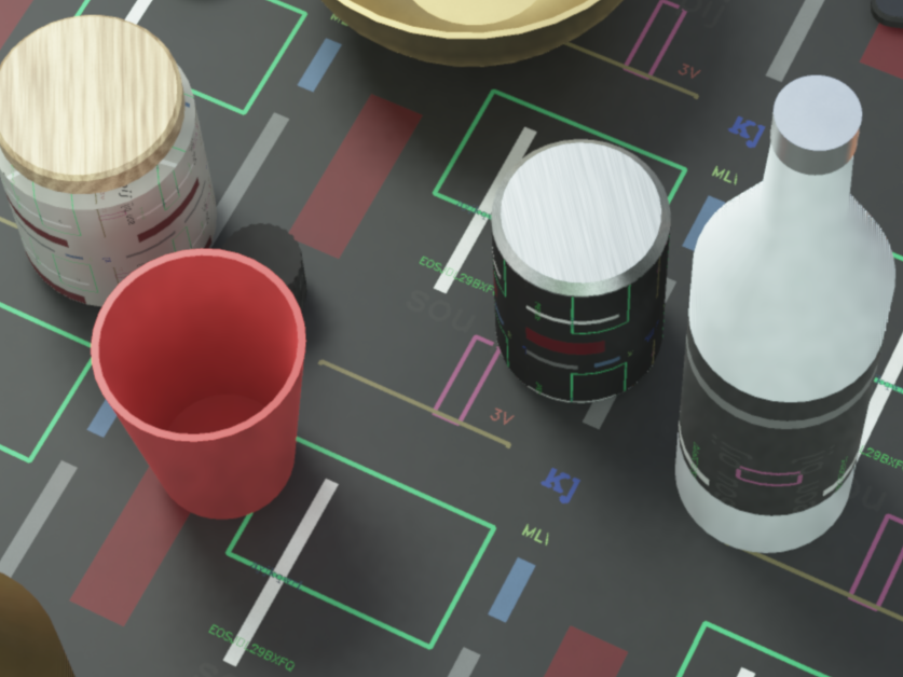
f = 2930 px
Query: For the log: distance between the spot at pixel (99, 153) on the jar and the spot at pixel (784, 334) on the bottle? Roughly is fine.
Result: 31 cm.
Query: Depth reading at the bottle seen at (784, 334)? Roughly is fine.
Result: 108 cm.
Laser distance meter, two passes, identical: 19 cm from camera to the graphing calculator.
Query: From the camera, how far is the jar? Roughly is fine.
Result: 122 cm.
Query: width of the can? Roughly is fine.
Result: 7 cm.
